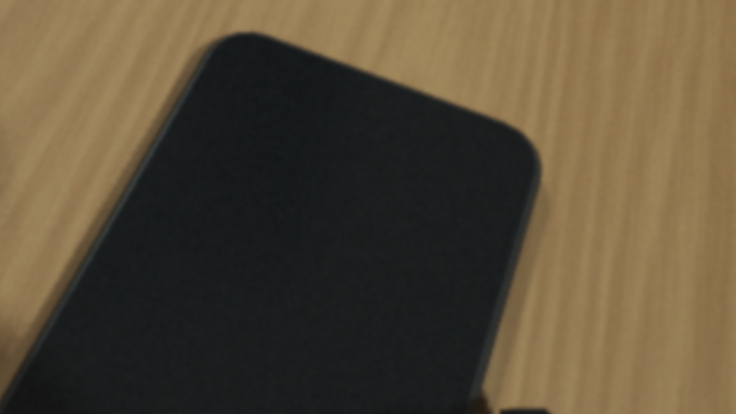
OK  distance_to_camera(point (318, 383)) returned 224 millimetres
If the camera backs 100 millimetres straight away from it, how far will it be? 324 millimetres
